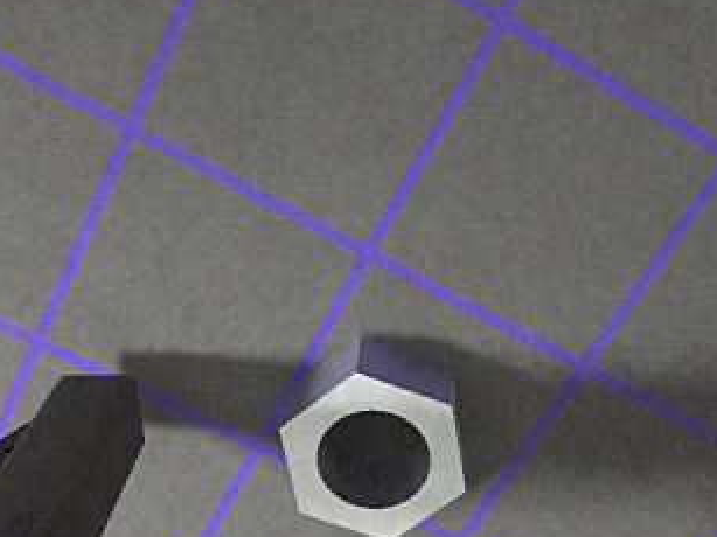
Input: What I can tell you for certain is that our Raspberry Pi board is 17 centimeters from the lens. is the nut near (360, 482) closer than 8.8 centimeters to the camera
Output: No.
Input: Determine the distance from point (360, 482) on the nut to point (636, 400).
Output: About 3.4 centimeters.
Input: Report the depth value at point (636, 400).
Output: About 12.3 centimeters.
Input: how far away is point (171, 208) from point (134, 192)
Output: About 0.4 centimeters.
